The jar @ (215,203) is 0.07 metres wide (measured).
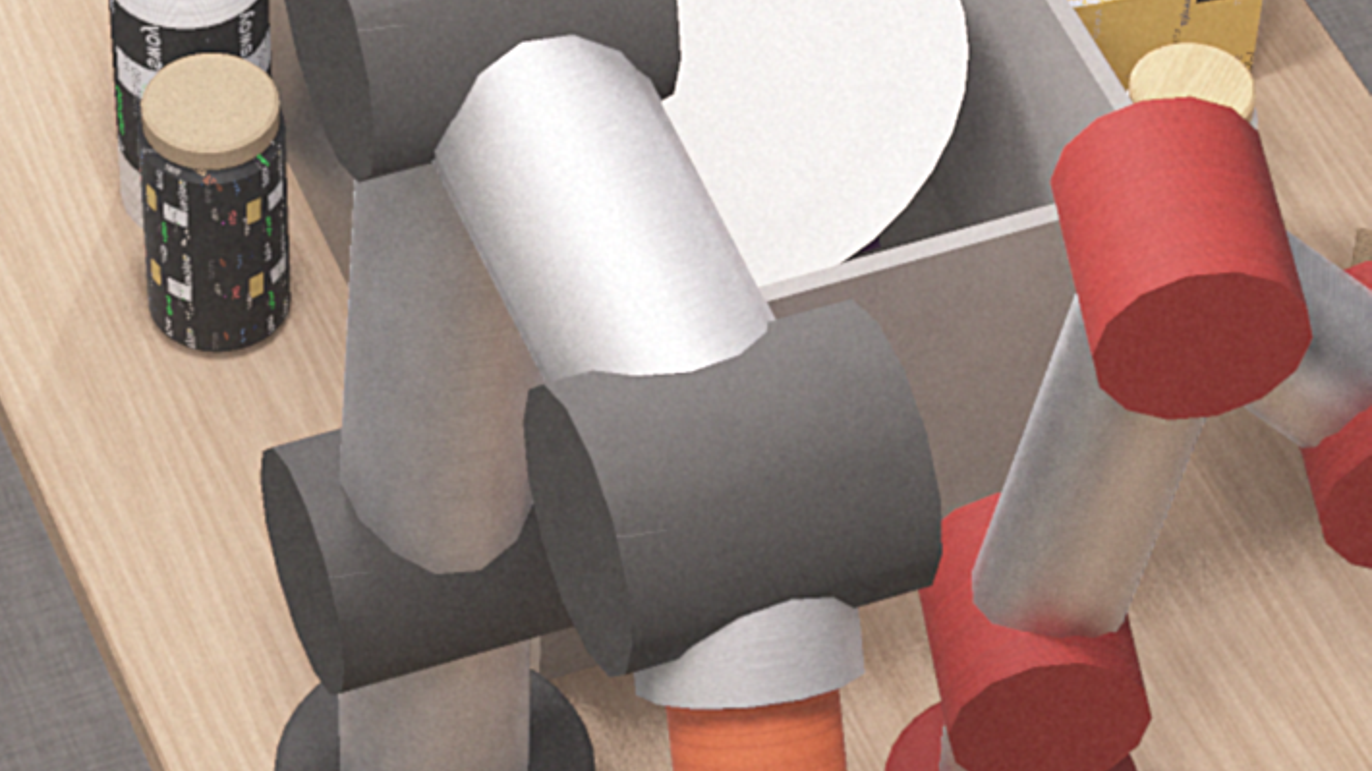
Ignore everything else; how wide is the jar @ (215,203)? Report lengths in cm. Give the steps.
True size ≈ 7.0 cm (from the question)
No estimate is needed, so the answer is 7.0 cm.
